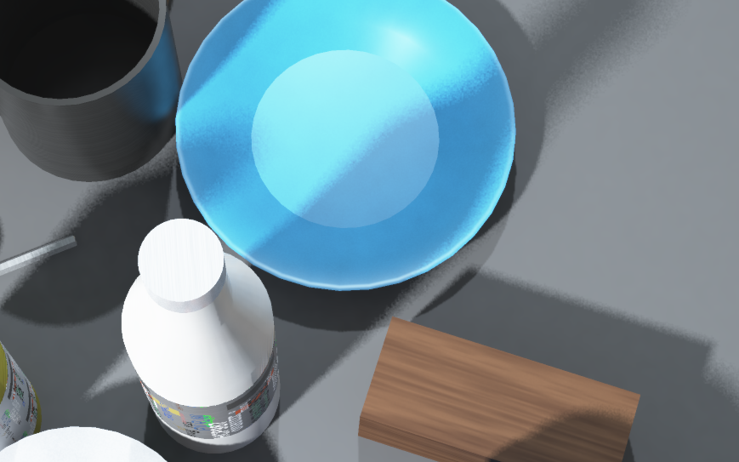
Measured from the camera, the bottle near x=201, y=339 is 28.3 inches away.
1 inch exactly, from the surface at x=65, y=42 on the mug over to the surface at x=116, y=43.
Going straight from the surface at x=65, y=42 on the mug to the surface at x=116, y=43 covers 1 inch.
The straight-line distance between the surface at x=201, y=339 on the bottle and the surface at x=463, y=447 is 6.8 inches.
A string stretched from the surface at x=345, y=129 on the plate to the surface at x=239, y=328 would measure 8.8 inches.
